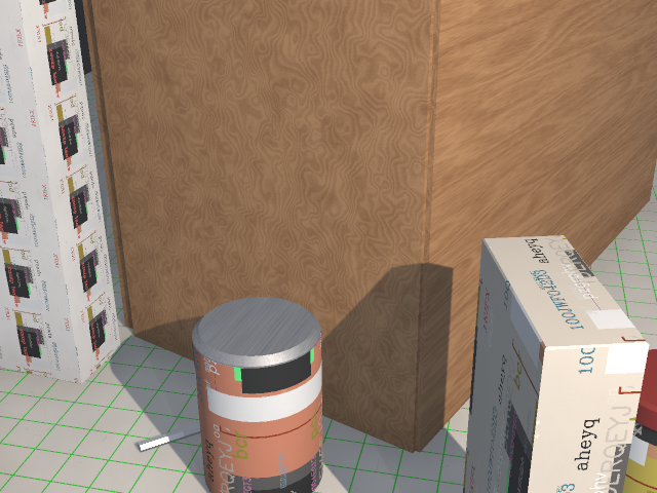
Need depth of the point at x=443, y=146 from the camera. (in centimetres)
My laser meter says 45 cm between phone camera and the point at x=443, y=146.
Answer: 45 cm
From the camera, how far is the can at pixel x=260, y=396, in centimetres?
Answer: 44 cm
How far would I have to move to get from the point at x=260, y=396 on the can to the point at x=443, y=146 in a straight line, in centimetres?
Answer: 17 cm
